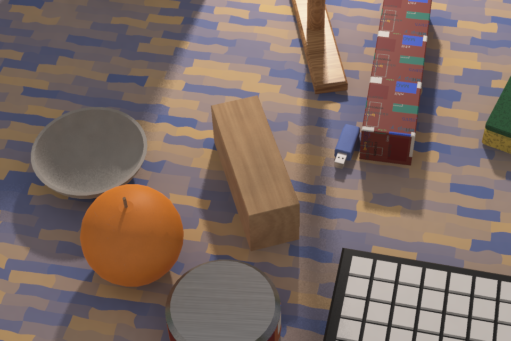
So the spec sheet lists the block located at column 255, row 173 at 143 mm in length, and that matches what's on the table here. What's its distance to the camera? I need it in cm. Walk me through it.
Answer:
Actual size = 14.3 cm (given)
Endpoints: (232, 100), (280, 243)
Size in pixels = sqrt((280 - 232)**2 + (243 - 100)**2) = 151 px
Focal length ~ 990 px
Depth = focal length * actual size / size in pixels = 990 * 14.3 / 151 = 93.8 cm
